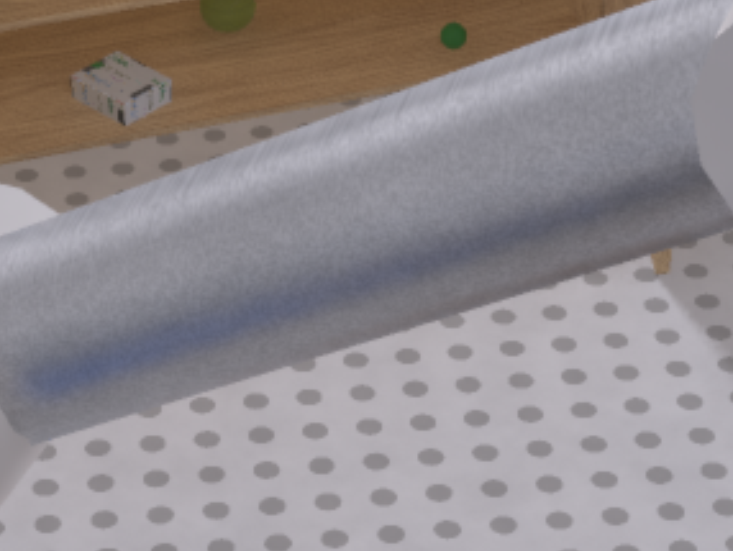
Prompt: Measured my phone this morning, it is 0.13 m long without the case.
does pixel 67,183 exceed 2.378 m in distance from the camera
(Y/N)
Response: Y

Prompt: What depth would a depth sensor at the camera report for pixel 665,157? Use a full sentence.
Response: In camera coordinates, pixel 665,157 has a depth of 0.625 m.

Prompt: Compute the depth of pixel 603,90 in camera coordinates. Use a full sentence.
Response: Relative to the camera, pixel 603,90 sits at a depth of 0.63 m.

